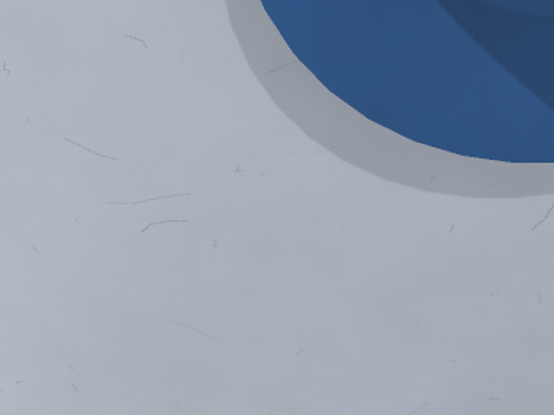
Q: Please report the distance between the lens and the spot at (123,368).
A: about 309 millimeters
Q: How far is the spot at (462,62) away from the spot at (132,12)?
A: about 81 millimeters
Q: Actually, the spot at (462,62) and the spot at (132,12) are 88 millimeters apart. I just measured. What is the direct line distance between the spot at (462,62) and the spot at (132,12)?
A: 88 millimeters
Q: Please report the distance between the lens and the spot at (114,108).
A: about 254 millimeters
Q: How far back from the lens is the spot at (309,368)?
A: about 334 millimeters
